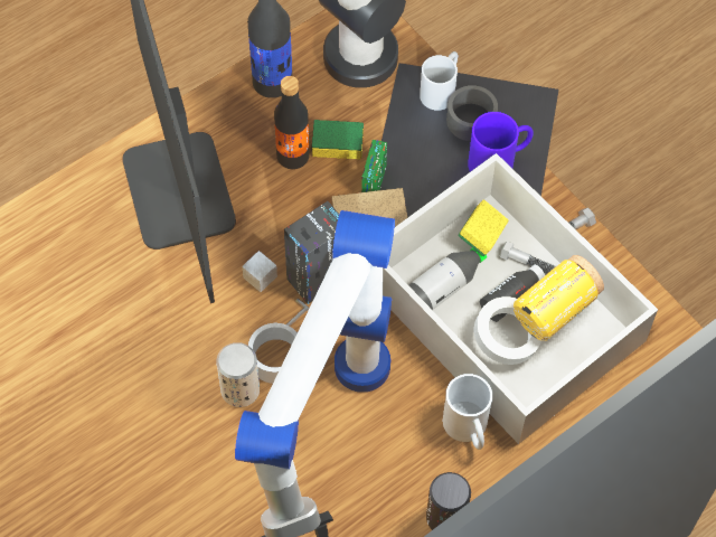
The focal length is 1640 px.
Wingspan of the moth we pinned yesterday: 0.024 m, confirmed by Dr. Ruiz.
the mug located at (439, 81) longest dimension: 0.1 m
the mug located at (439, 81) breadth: 0.06 m
